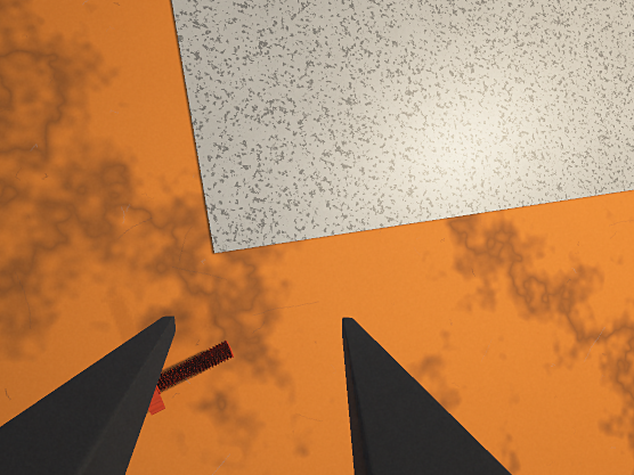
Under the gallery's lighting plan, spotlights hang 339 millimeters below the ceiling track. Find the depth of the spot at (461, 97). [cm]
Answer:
Estimated at 27.1 cm.
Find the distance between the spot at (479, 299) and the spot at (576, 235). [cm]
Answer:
Just about 7.3 cm.
